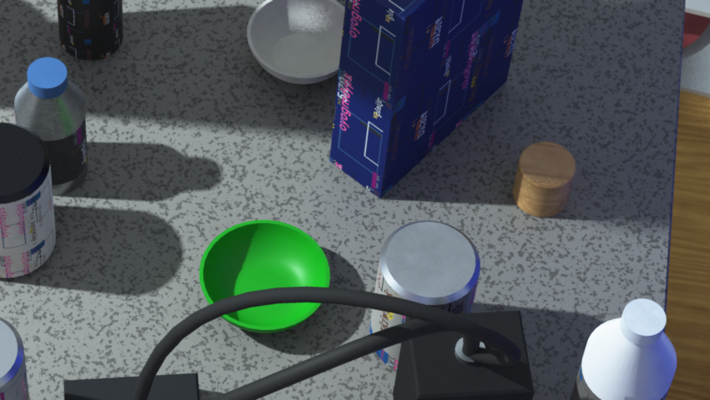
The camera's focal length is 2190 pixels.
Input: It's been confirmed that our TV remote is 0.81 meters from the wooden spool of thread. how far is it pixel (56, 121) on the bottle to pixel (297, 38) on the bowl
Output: 0.26 meters
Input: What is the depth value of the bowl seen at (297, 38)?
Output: 1.85 meters
